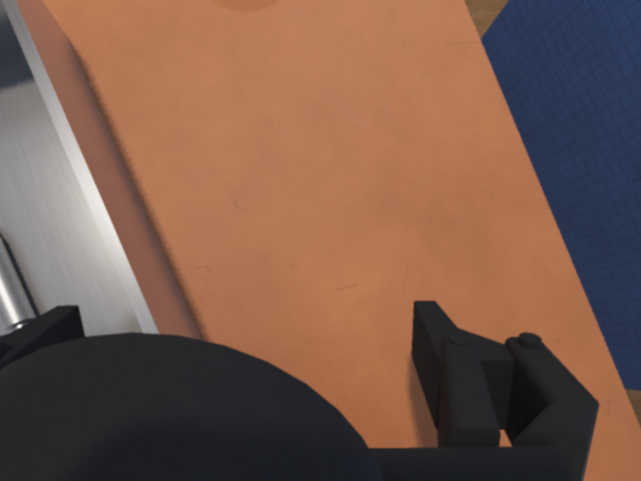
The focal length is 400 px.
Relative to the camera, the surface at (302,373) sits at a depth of 151 mm.
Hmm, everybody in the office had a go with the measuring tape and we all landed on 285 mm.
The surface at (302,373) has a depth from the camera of 285 mm.
